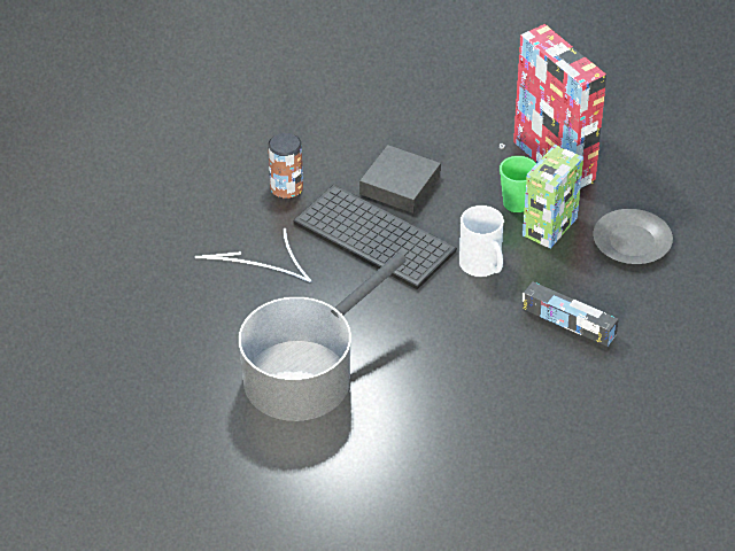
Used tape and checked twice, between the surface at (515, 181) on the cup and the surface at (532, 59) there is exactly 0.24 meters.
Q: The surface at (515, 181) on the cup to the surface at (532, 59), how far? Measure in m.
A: 0.24 meters
